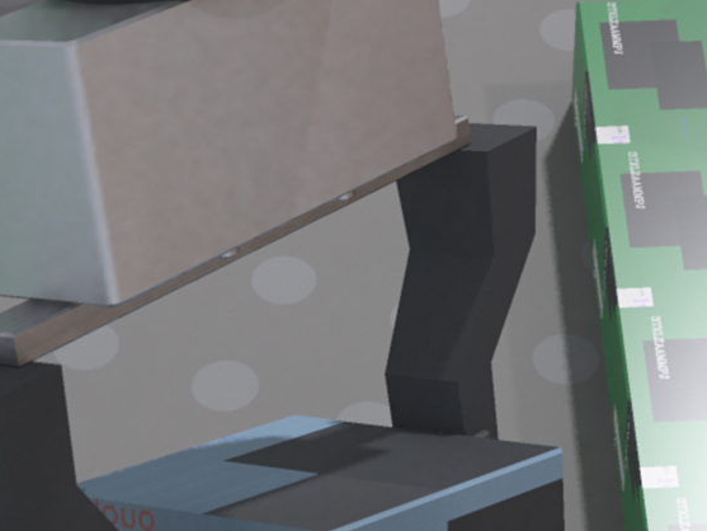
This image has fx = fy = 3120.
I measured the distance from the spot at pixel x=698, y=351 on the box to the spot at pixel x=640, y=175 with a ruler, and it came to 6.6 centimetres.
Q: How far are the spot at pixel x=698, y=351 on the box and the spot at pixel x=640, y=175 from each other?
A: It's 6.6 centimetres, as stated.
